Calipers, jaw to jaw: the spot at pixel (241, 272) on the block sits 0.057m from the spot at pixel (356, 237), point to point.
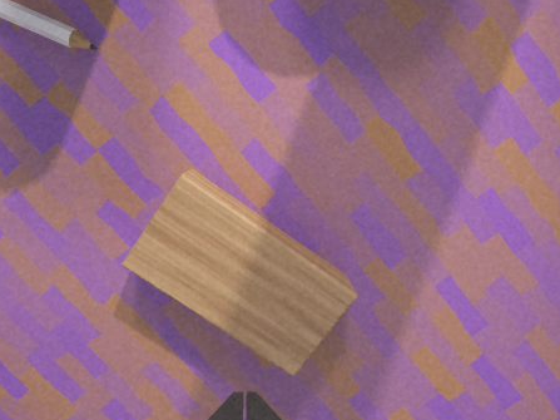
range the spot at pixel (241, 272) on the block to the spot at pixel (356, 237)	0.057m.
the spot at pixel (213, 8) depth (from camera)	0.172m.
